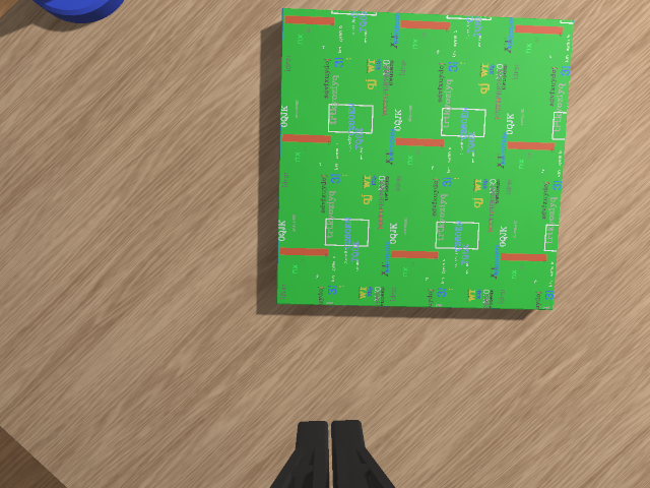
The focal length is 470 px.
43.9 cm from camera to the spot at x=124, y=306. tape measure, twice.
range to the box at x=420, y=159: 40.9 cm
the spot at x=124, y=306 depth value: 43.9 cm
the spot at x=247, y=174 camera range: 43.1 cm
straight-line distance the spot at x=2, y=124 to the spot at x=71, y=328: 19.6 cm
